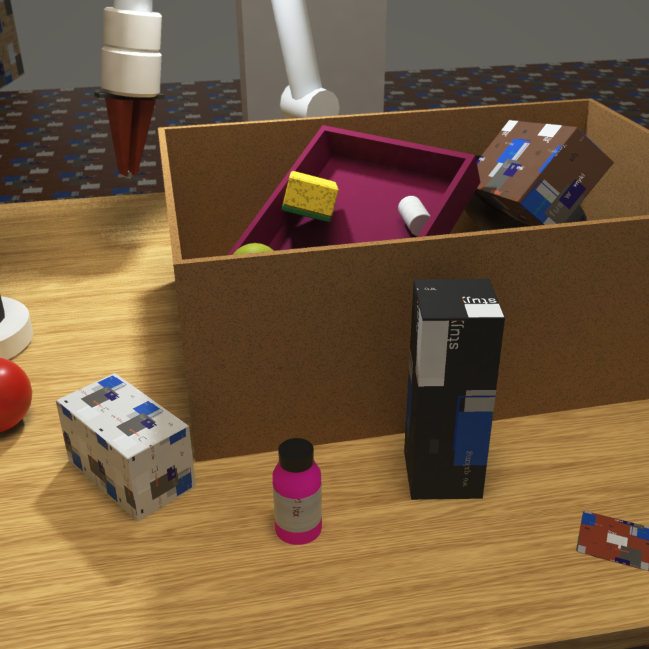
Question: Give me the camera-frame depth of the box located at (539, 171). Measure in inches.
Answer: 33.5 inches.

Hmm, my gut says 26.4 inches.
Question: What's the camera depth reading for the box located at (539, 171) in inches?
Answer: 33.5 inches.

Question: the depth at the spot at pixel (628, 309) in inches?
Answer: 32.6 inches.

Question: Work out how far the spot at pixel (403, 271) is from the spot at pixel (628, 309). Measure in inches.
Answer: 9.9 inches.

